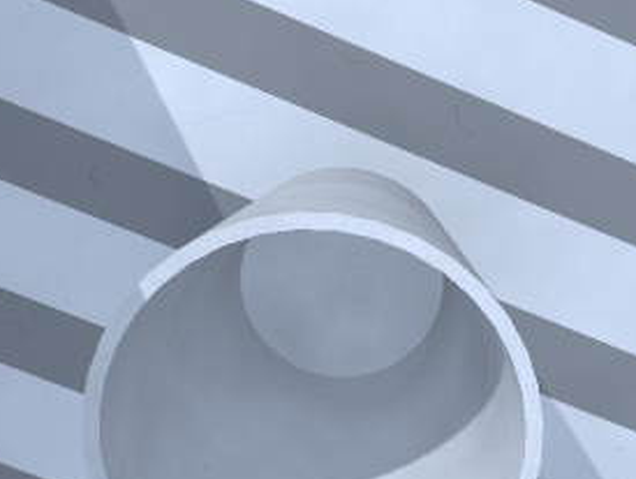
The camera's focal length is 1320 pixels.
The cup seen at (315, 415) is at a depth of 31.9 cm.
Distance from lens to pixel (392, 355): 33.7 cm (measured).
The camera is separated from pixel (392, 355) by 33.7 cm.
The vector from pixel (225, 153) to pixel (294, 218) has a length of 11 cm.
